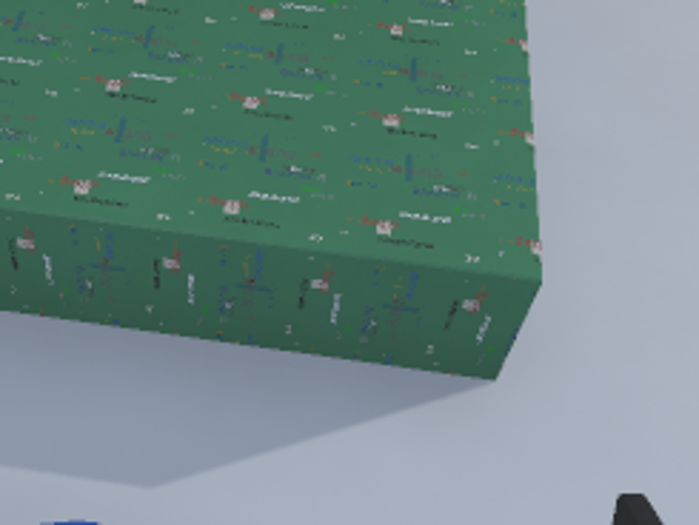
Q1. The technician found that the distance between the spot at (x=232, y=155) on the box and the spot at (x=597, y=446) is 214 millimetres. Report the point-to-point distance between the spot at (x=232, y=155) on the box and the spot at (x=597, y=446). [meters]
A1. 0.214

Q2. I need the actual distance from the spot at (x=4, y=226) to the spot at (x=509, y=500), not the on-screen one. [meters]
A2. 0.253

